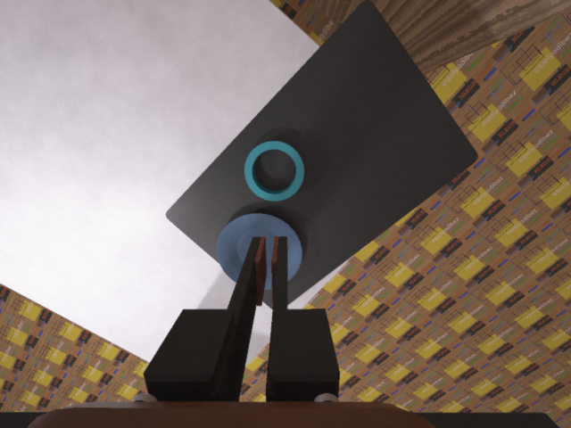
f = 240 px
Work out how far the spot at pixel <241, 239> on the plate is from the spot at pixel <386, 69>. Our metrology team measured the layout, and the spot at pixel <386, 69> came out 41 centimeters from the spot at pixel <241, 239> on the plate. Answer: I get 41 centimeters.
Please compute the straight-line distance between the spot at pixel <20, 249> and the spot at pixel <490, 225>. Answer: I get 192.6 centimeters.
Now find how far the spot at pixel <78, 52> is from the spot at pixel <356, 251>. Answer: Straight line: 62.8 centimeters.
